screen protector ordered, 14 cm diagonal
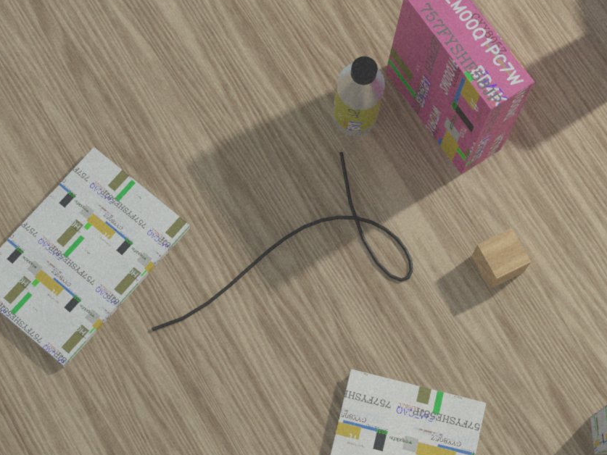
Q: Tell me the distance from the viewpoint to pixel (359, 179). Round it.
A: 173 cm
